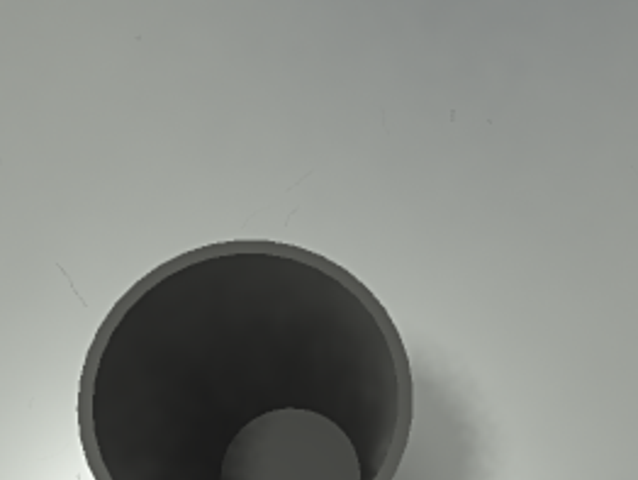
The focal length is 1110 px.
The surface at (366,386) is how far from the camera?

26.8cm from the camera.

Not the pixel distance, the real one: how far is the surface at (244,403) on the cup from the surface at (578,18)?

Around 17.3cm, point to point.

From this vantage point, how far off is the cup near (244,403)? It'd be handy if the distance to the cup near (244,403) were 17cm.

About 31.8cm from the camera.

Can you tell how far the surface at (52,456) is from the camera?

Around 33.7cm.

